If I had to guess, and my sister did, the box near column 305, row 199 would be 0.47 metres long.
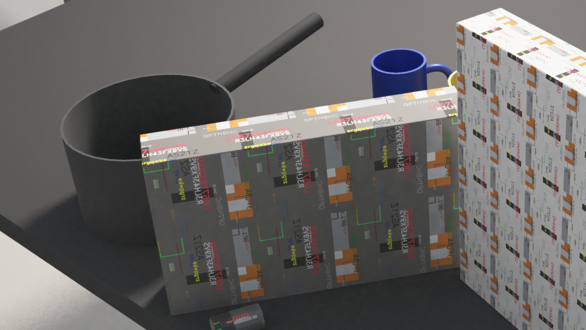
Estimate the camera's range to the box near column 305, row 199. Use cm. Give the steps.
Actual span ≈ 30.5 cm
Edge pixels: (153, 225), (458, 178)
Span in pixels = √((458 − 153)² + (225 − 178)²) = 309 px
Focal length ≈ 1120 px
Depth = focal length × actual span ÷ span in pixels = 1120 × 30.5 ÷ 309 = 110.6 cm
